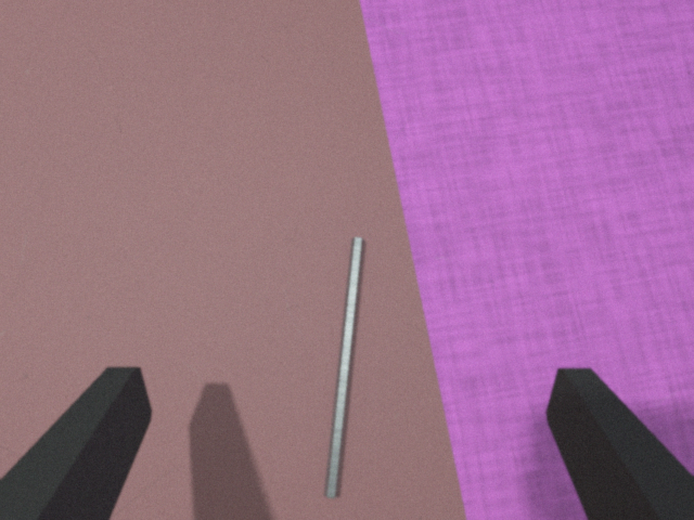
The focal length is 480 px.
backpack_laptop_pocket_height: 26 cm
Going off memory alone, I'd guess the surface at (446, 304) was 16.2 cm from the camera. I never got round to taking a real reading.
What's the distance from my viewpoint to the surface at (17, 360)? 12.7 cm.
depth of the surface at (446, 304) 13.7 cm.
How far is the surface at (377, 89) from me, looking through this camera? 15 cm.
